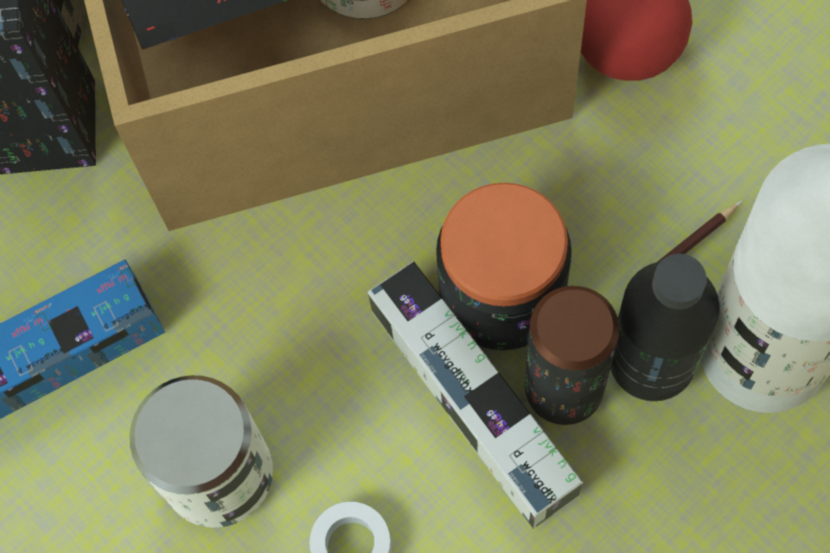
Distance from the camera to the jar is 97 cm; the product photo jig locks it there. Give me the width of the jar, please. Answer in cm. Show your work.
Depth ≈ 97.0 cm, as given
Edges: (442, 225), (546, 293)
Size in the image = √((546 - 442)² + (293 - 225)²) = 124 px
Focal length ≈ 1540 px
Actual size = depth × size in the image / focal length = 97.0 × 124 / 1540 = 7.8 cm
